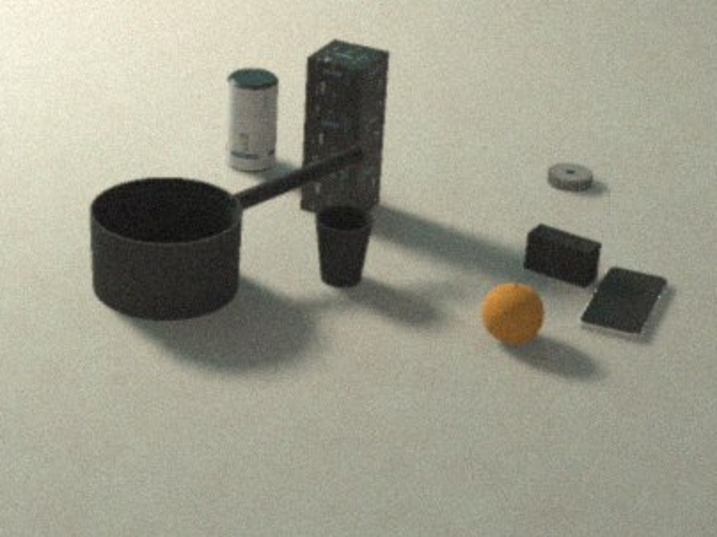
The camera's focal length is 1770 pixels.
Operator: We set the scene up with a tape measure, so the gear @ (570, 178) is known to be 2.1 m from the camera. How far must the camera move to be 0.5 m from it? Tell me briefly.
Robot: Going by the figure you gave, it's 1.6 m.
